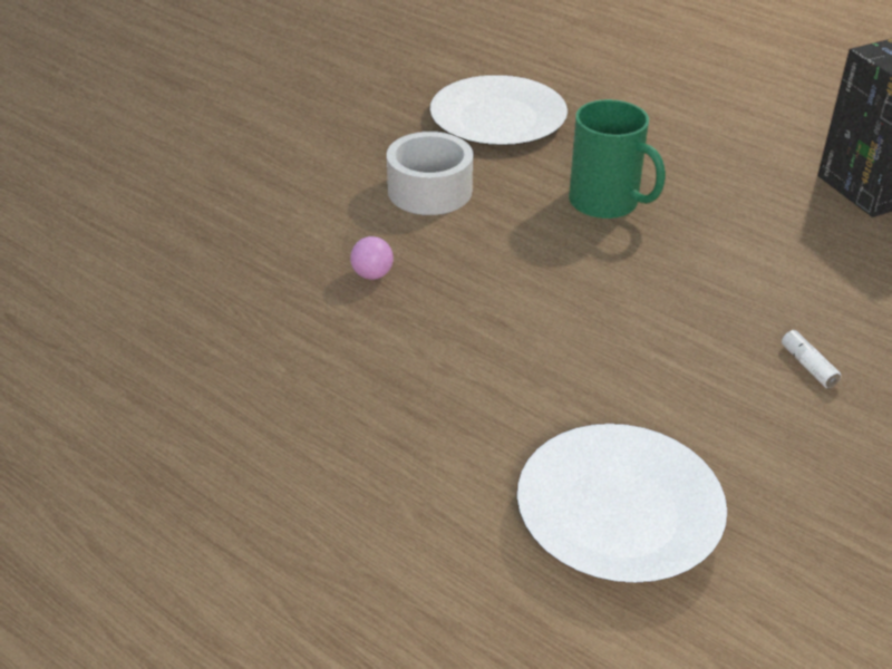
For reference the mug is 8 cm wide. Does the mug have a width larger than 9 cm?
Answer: no
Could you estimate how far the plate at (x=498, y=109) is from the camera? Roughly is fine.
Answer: ~116 cm
